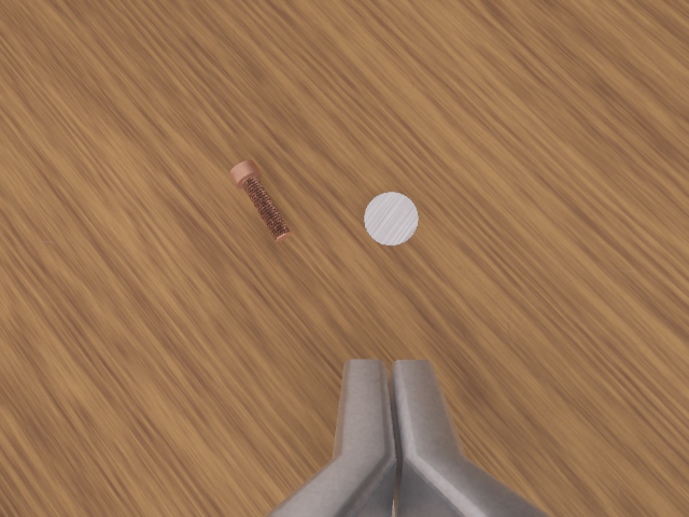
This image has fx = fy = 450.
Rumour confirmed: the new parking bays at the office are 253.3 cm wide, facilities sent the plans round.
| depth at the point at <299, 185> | 20.2 cm |
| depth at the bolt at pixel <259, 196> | 19.4 cm |
